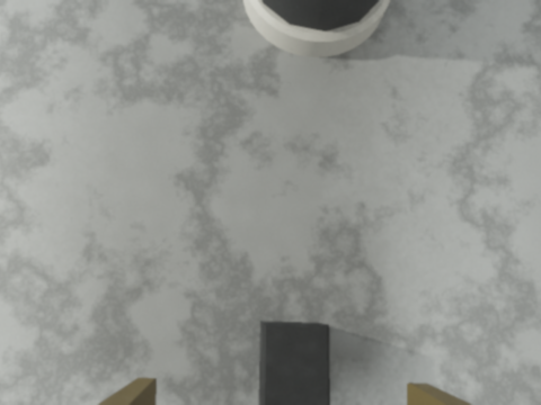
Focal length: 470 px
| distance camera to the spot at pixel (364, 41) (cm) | 29.2 |
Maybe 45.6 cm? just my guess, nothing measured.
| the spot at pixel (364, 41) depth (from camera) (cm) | 29.2 |
